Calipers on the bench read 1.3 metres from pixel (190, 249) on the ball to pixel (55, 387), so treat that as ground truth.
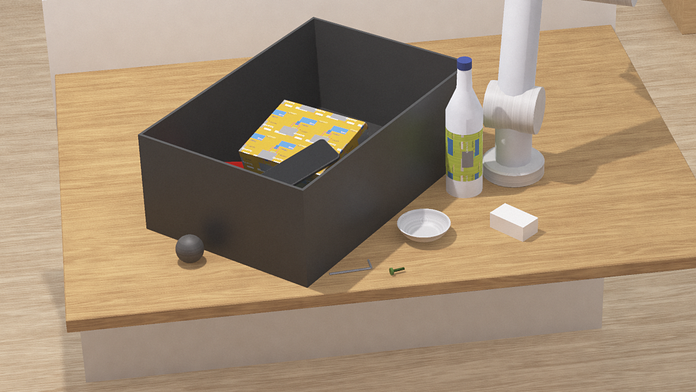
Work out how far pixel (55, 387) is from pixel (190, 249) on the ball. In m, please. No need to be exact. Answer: 1.3 metres.
